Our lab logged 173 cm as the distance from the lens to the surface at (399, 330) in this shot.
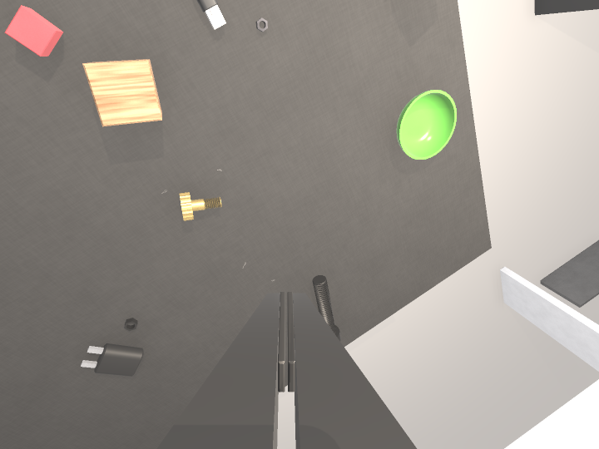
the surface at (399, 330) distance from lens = 173 cm
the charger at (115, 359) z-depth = 34 cm
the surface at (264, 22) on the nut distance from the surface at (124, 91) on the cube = 12 cm
